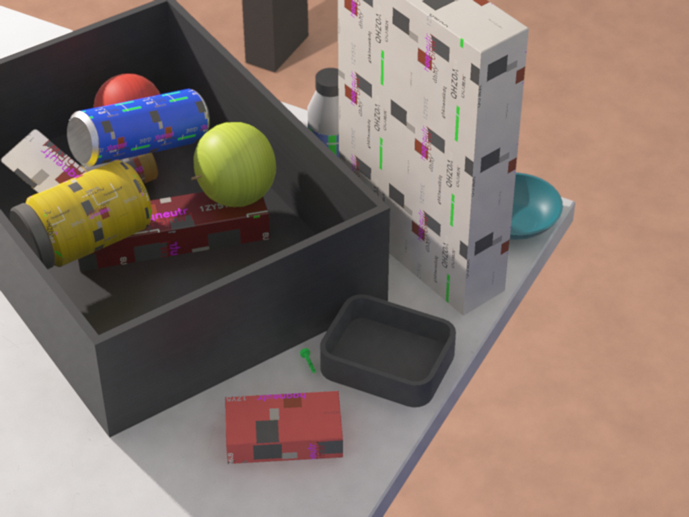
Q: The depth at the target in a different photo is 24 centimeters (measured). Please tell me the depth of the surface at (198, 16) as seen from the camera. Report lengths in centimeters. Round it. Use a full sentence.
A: The surface at (198, 16) is at a depth of 339 centimeters.
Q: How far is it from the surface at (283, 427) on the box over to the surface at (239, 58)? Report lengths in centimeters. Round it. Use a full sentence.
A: Measured point to point, the surface at (283, 427) on the box and the surface at (239, 58) are 195 centimeters apart.
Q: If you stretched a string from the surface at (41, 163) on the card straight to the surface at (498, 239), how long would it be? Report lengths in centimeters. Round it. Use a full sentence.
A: In the real scene, the surface at (41, 163) on the card and the surface at (498, 239) are separated by 46 centimeters, point to point.
